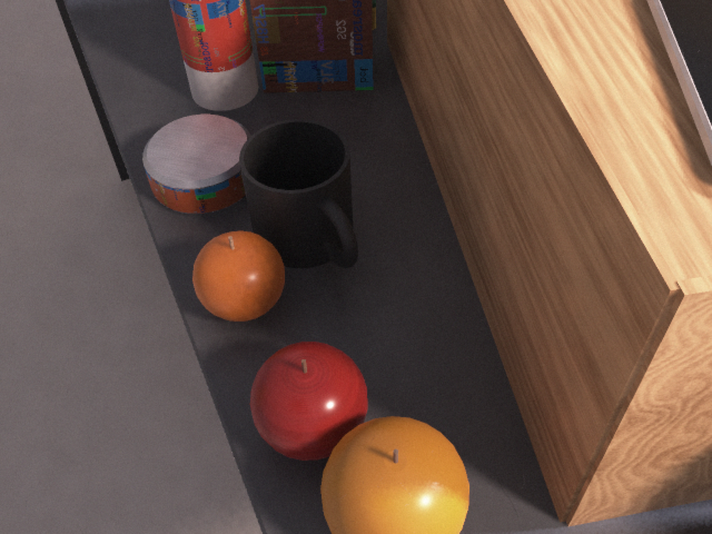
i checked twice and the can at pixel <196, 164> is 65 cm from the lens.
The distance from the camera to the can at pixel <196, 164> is 65 cm.
